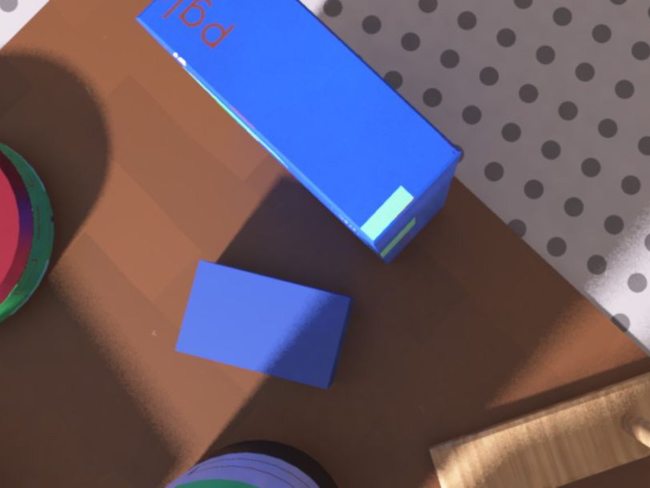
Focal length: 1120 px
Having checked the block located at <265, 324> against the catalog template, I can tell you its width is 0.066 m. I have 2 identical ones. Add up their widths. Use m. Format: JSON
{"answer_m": 0.132}
